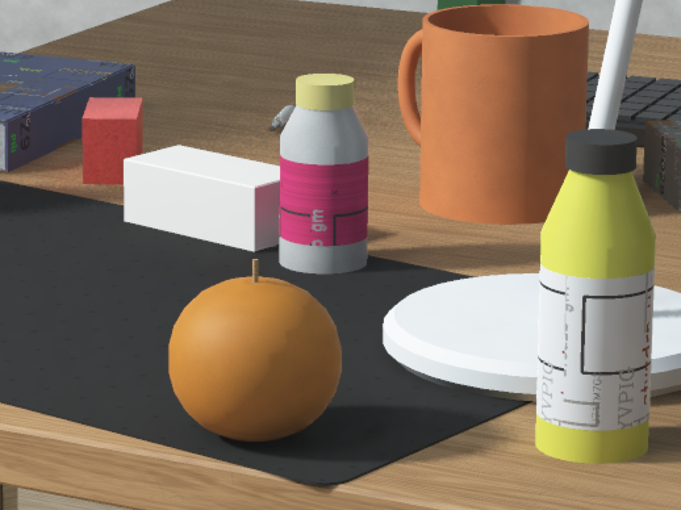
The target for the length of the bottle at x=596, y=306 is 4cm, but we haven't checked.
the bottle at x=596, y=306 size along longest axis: 14cm
